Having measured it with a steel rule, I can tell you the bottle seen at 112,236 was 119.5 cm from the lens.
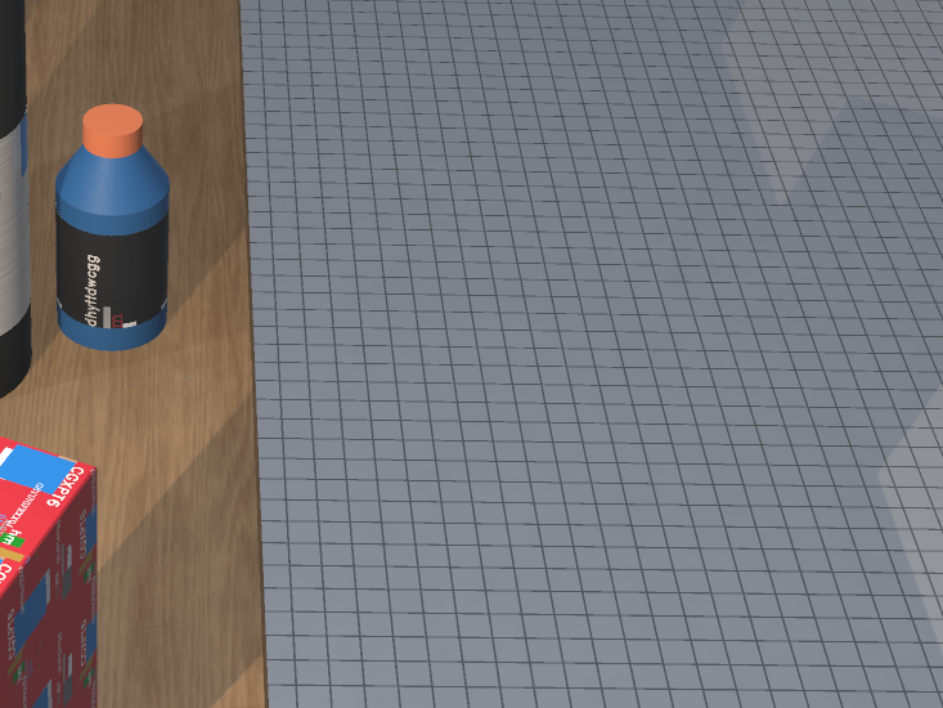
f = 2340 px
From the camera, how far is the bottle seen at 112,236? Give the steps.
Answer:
Distance = 119.5 cm (your figure)
So the depth is 119.5 cm.
